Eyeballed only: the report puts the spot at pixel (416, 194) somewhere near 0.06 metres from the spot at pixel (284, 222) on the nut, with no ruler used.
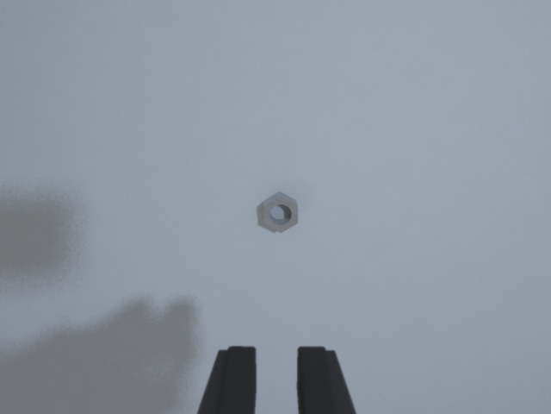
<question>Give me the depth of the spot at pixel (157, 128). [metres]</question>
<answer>0.23 metres</answer>
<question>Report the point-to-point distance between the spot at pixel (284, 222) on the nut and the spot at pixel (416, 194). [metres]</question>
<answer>0.08 metres</answer>
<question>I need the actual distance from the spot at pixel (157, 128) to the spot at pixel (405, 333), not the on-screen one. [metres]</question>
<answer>0.2 metres</answer>
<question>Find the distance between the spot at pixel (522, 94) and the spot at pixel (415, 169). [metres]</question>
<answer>0.07 metres</answer>
